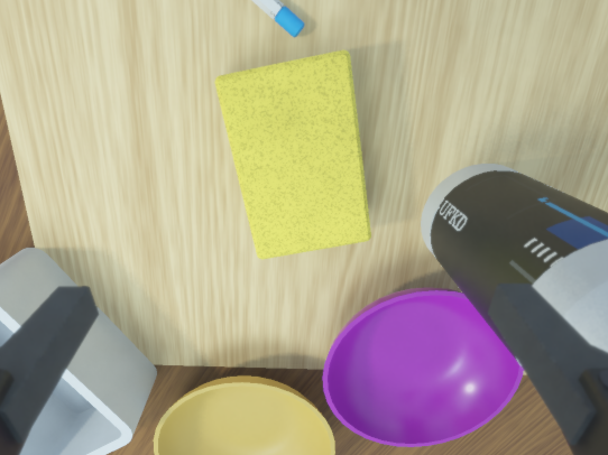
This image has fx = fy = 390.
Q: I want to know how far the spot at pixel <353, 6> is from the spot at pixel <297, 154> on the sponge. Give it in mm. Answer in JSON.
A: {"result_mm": 79}
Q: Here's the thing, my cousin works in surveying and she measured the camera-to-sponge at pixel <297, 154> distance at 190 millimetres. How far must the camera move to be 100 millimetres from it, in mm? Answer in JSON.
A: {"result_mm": 90}
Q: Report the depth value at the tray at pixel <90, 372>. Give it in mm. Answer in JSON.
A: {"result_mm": 224}
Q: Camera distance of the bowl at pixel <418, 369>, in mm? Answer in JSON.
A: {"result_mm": 284}
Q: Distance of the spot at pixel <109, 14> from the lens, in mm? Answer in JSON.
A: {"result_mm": 187}
